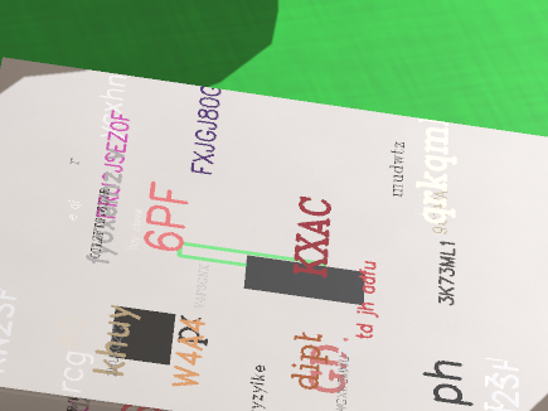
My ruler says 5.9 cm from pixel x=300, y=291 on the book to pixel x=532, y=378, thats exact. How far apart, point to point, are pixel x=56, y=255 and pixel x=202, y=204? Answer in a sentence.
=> Taking depth into account, pixel x=56, y=255 and pixel x=202, y=204 are 4.1 cm apart.
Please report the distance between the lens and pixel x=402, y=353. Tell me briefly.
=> The camera is separated from pixel x=402, y=353 by 67.9 cm.
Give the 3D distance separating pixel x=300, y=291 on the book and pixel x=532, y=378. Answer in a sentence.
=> Measured point to point, pixel x=300, y=291 on the book and pixel x=532, y=378 are 5.9 cm apart.
